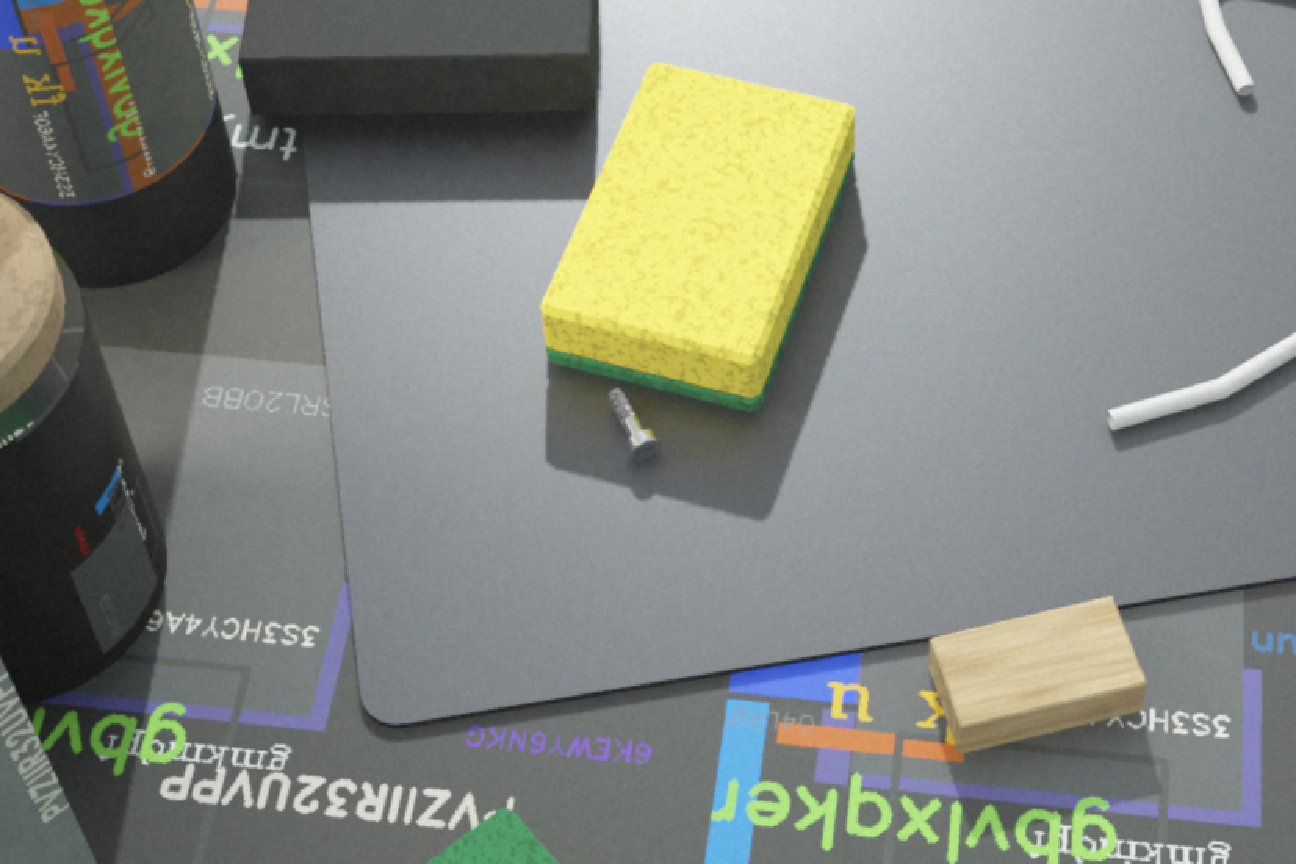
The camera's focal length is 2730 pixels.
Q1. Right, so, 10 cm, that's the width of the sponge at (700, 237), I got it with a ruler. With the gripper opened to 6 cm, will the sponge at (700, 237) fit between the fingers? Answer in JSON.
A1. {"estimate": false}

